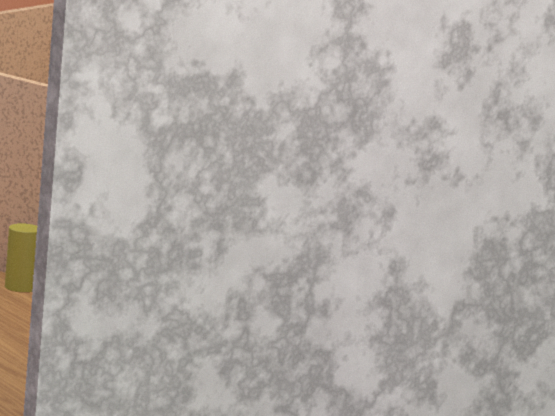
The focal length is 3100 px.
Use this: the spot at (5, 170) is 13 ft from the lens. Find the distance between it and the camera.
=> 13 ft
